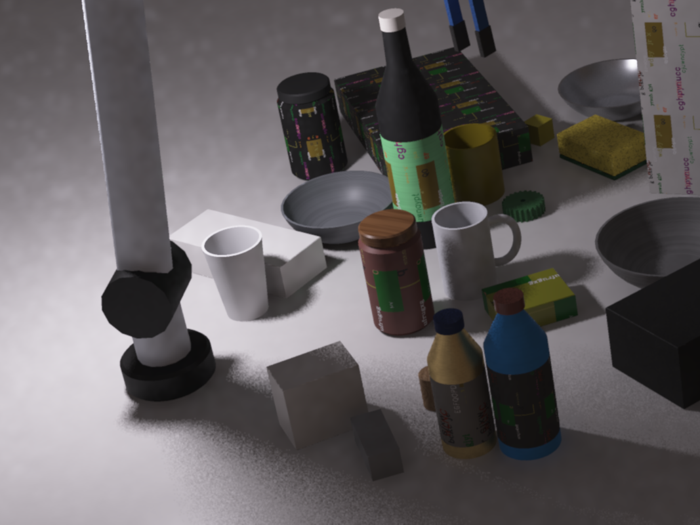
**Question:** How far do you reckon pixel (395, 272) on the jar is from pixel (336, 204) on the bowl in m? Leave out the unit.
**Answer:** 0.35

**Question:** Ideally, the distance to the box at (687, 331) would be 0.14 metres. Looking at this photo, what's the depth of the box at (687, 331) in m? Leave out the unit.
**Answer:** 1.85

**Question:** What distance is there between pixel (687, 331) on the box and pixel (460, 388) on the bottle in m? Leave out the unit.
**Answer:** 0.24

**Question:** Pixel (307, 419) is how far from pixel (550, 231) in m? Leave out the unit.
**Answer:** 0.48

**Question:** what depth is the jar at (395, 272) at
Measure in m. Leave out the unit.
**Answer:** 2.03

